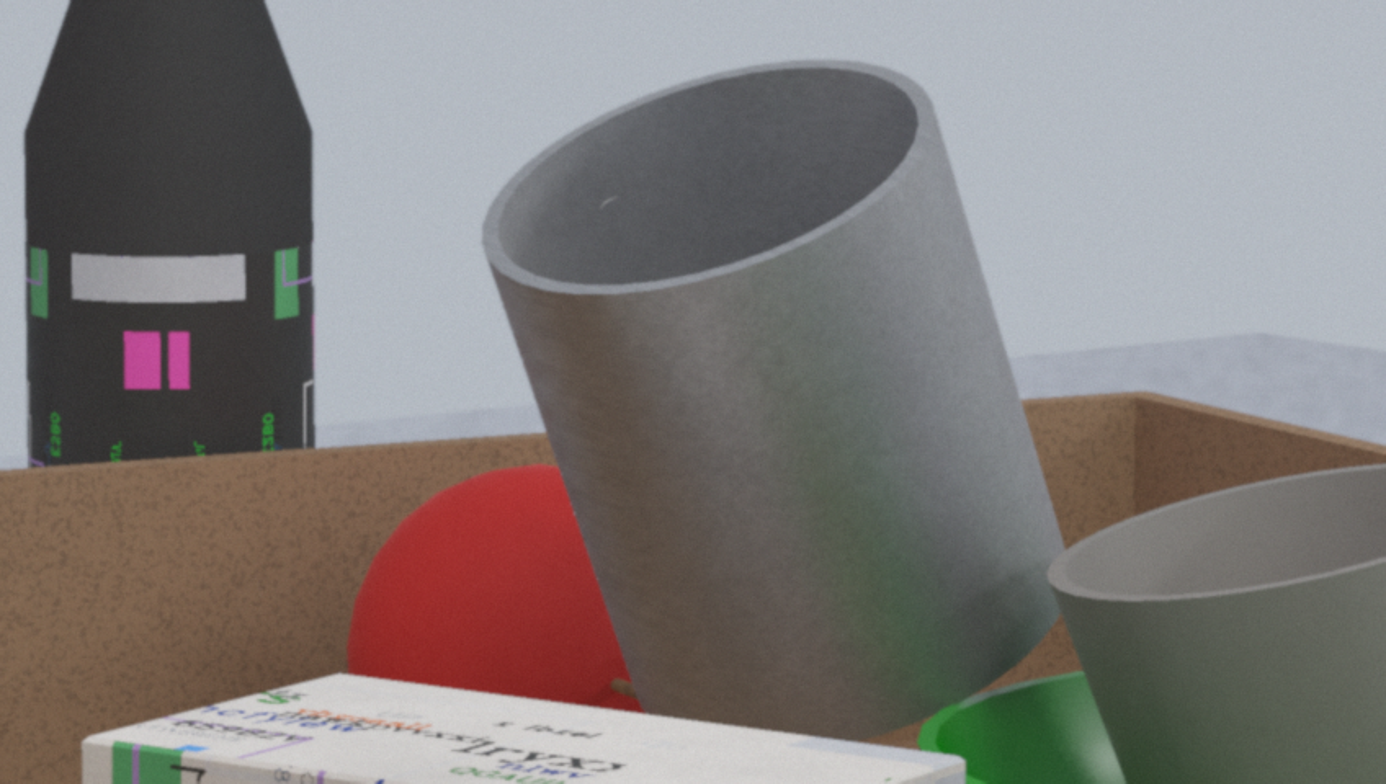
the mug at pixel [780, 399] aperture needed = 8.1 centimetres
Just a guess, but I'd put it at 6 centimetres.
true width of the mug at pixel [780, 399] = 8.1 centimetres
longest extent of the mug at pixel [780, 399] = 12.4 centimetres
